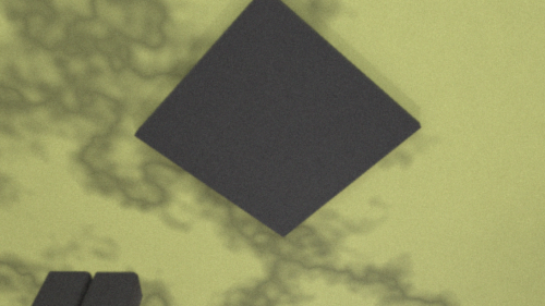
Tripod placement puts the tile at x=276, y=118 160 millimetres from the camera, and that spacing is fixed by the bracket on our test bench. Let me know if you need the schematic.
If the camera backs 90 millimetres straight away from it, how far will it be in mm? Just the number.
250
